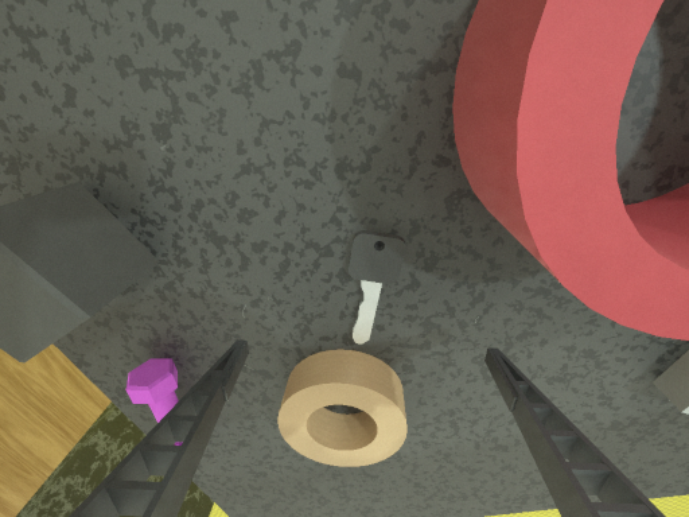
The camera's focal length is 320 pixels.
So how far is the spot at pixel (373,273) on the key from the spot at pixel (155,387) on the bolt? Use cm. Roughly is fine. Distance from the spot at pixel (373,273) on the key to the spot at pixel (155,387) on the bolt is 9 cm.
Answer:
You said it's 9 cm.
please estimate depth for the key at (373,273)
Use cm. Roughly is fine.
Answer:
Depth: 10 cm.
